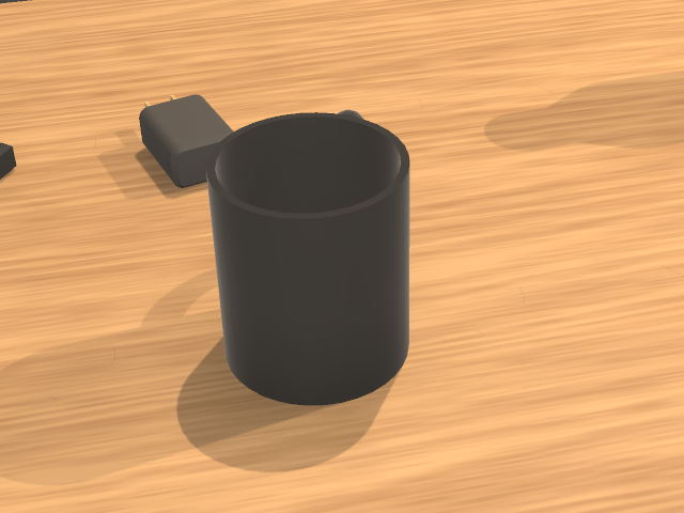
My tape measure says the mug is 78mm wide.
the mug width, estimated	78mm.
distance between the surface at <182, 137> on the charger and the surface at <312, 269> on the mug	198mm.
